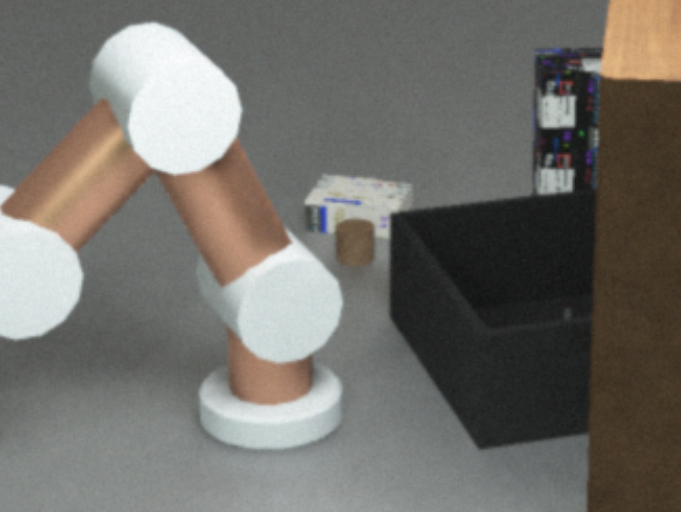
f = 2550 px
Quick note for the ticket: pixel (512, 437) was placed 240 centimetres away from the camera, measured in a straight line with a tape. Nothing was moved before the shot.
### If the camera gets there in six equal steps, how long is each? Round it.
40 centimetres

